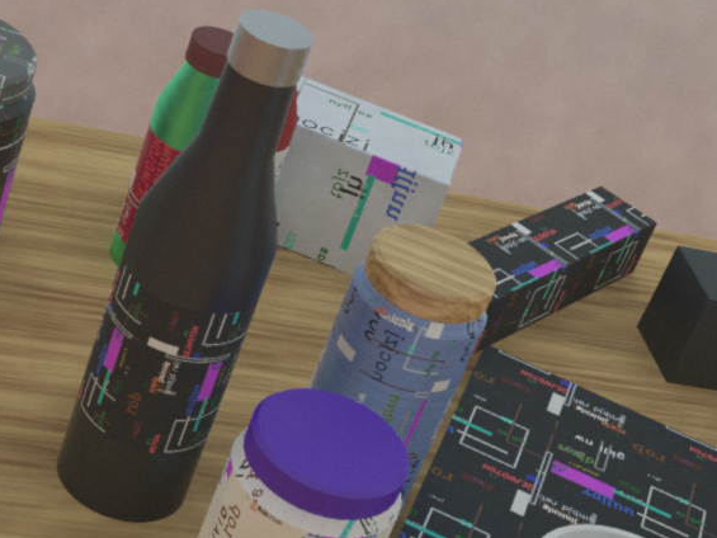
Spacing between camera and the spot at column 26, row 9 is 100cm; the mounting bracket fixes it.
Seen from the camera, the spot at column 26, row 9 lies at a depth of 100cm.
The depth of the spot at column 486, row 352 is 74cm.
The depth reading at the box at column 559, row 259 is 78.2cm.
